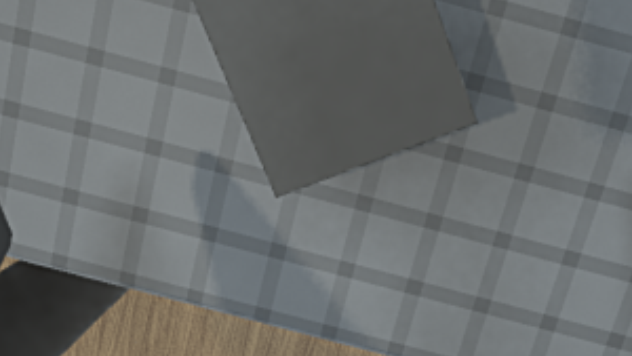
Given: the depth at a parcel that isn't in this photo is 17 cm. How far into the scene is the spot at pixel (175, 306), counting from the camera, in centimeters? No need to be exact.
111 cm

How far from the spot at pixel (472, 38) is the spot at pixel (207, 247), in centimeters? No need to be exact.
7 cm

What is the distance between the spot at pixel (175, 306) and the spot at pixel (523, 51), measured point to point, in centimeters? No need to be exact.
103 cm

